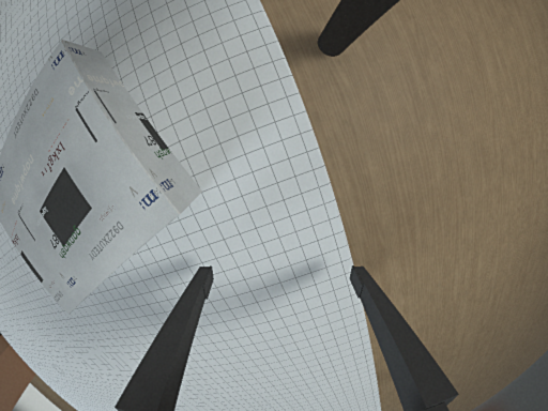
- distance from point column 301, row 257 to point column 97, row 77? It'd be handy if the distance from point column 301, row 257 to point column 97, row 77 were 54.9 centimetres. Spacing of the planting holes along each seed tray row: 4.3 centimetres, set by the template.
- 20.7 centimetres
